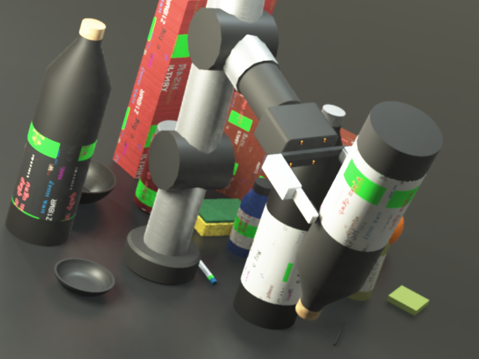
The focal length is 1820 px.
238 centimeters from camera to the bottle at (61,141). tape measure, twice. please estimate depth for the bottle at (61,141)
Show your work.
Distance from the camera: about 238.0 cm, as given
There's nothing to calculate: the depth is 238.0 cm.
